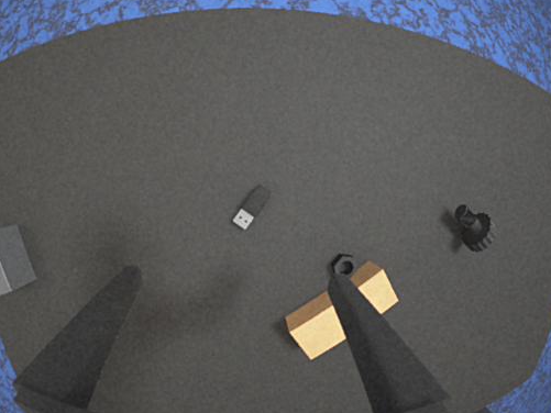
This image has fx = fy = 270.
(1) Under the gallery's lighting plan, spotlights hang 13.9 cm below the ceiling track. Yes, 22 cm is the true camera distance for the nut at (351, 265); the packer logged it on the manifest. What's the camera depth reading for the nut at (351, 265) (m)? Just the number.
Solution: 0.22
